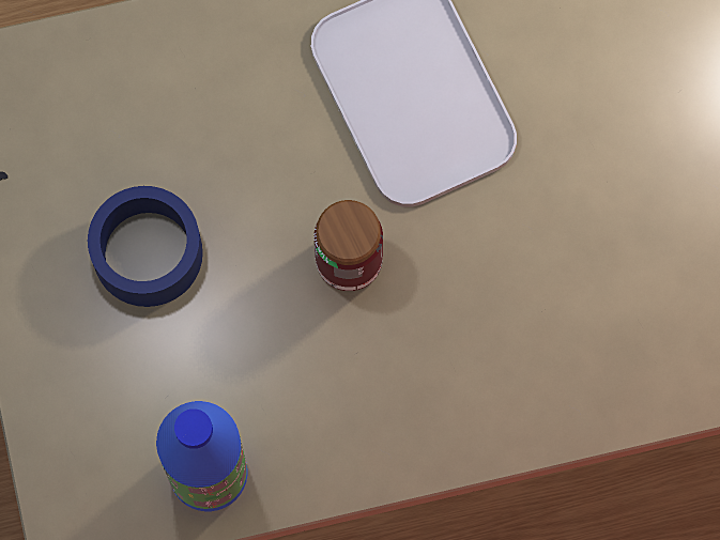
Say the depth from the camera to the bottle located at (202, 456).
6.8 feet
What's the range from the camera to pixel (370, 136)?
7.6 feet
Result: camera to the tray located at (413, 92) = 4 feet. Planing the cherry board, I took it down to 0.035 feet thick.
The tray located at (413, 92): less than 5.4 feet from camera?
yes
